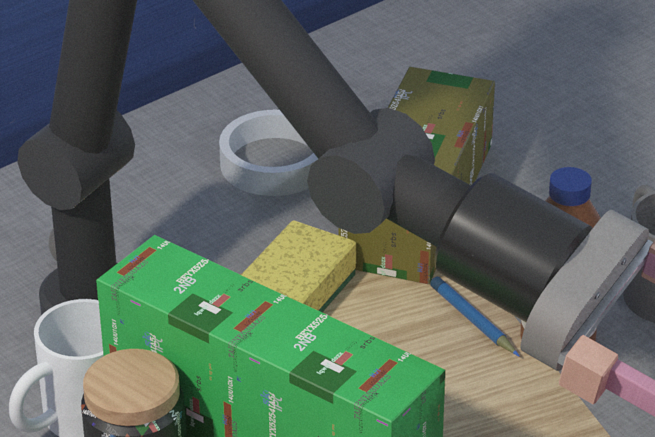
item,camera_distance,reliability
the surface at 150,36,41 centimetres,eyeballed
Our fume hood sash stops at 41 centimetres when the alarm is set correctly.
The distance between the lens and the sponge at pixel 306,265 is 162 centimetres.
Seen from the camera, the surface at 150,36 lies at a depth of 200 centimetres.
